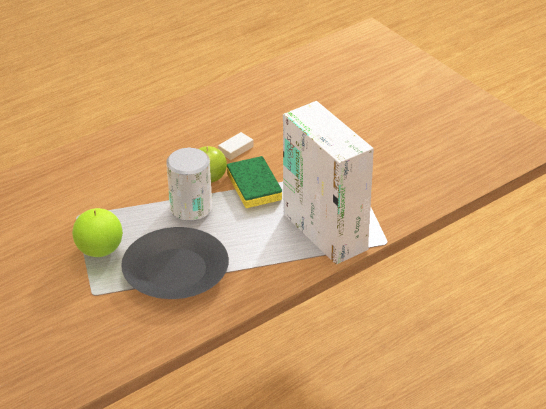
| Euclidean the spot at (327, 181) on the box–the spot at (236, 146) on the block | 0.35 metres |
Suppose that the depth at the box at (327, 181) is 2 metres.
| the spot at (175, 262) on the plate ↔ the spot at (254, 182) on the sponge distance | 0.22 metres |
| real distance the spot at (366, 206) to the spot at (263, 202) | 0.23 metres |
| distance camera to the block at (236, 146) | 2.3 metres |
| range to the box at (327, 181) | 2 metres |
